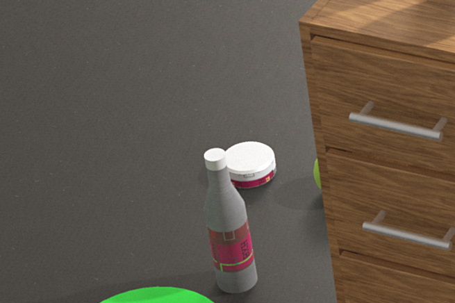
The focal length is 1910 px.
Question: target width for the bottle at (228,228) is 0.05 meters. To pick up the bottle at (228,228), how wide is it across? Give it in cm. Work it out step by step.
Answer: Depth: about 275.3 cm
Edge pixels: (206, 224), (247, 216)
Apparent size = sqrt((247 - 206)^2 + (224 - 216)^2) = 42 px
Real size = depth * apparent size / focal length = 275.3 * 42 / 1910 = 6.1 cm
